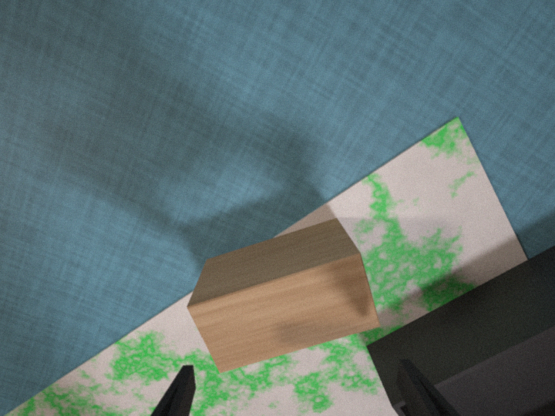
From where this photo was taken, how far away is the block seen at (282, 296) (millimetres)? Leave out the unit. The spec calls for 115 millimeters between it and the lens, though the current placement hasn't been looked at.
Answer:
146
